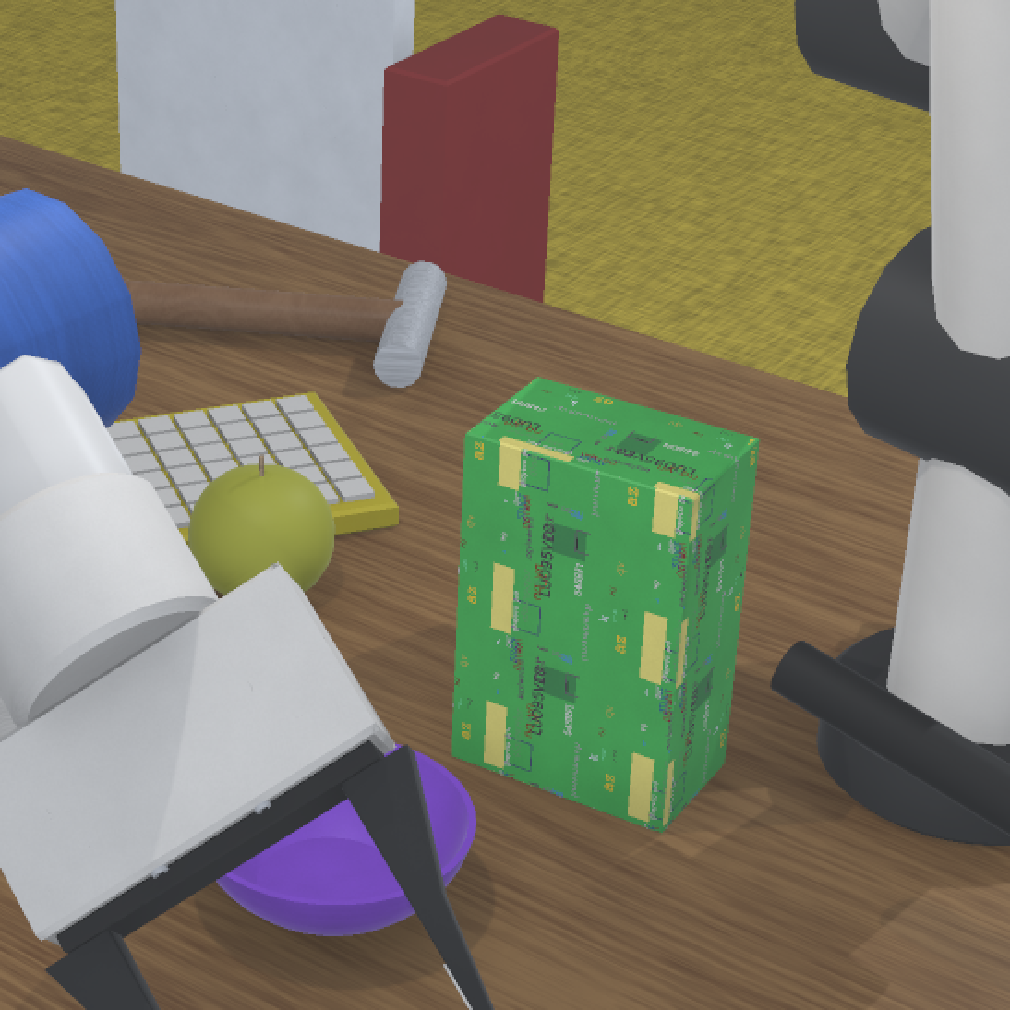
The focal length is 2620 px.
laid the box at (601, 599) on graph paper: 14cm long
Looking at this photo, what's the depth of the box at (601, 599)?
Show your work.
Physical span ~ 14.0 cm (as stated)
Edges: (573, 800), (616, 400)
Apparent span = sqrt((616 - 573)**2 + (800 - 400)**2) = 402 px
Depth = focal length * physical span / apparent span = 2620 * 14.0 / 402 = 91.2 cm
